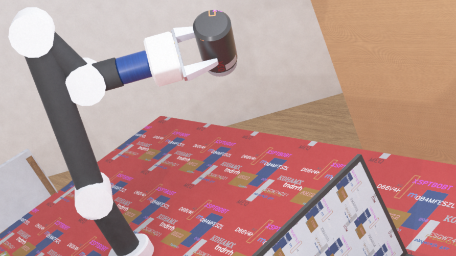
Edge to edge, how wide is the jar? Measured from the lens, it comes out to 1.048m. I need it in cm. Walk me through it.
Depth = 104.8 cm (your figure)
Edge pixels: (198, 46), (233, 39)
Size in the image = sqrt((233 - 198)**2 + (46 - 39)**2) = 36 px
Focal length ~ 610 px
Physical size = depth * size in the image / focal length = 104.8 * 36 / 610 = 6.2 cm
